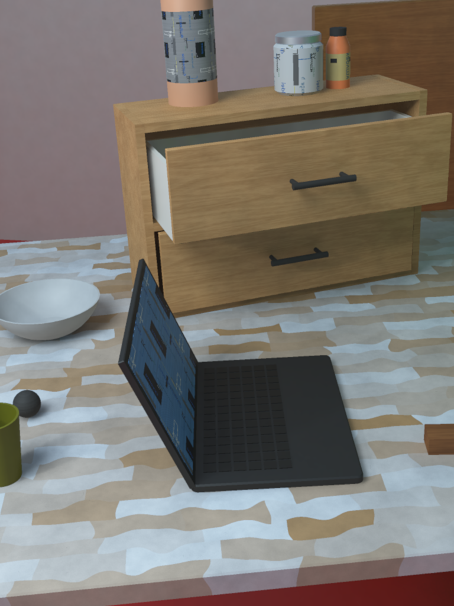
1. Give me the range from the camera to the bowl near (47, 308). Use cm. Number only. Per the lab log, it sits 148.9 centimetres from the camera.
148.9
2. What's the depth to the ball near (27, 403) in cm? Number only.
115.7
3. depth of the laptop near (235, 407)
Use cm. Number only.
115.2
